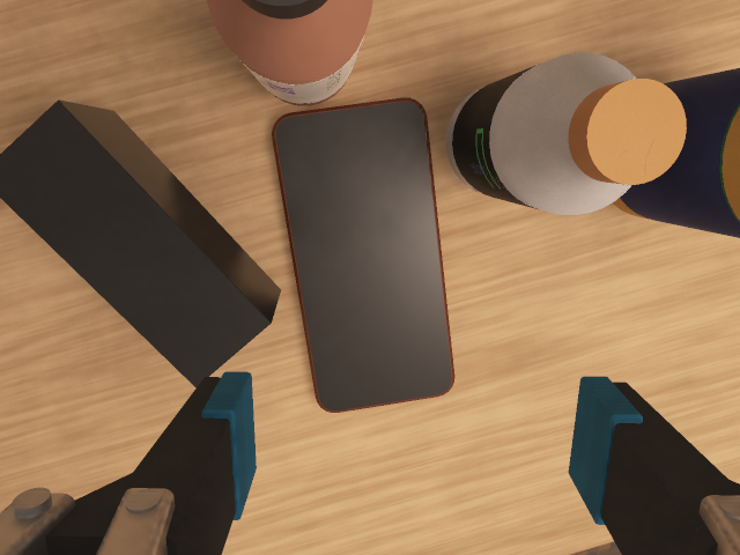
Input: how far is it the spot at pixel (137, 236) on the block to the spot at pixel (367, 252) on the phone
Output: 4.4 in
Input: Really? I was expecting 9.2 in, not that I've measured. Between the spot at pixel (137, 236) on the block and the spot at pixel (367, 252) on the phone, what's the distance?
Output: 4.4 in
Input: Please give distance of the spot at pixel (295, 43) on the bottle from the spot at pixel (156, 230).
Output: 4.2 in
